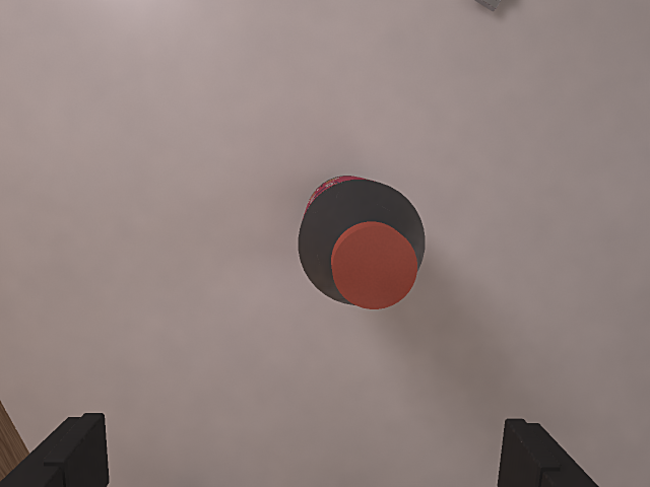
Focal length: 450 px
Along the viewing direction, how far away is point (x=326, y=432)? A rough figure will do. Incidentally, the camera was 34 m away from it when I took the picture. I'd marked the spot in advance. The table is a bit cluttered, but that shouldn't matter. I think there's been a mix-up: it looks like 34 cm, not 34 m.
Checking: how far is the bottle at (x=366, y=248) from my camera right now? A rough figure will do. 16 cm
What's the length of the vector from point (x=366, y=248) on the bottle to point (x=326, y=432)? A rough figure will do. 24 cm
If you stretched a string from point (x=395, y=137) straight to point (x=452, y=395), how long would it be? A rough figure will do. 20 cm
